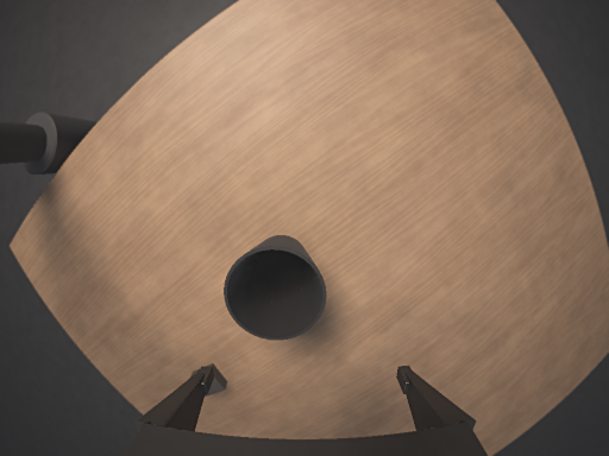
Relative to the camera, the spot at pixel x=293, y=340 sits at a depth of 38.8 centimeters.
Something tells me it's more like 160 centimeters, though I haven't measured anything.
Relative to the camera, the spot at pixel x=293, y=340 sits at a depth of 38.8 centimeters.
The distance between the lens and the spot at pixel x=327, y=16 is 31.4 centimeters.
